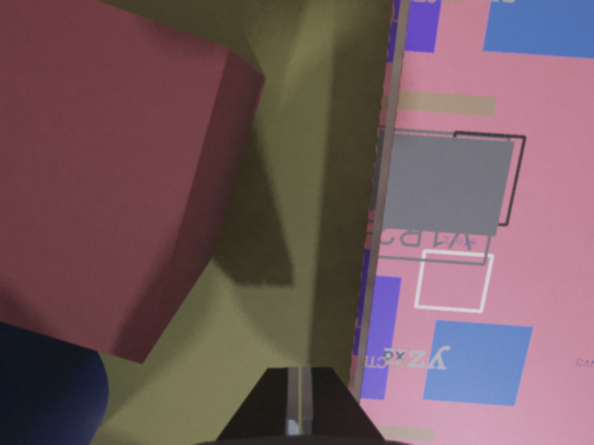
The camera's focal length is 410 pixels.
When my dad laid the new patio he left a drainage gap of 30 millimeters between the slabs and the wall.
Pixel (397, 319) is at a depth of 92 millimeters.
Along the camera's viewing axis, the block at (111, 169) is 55 millimeters out.
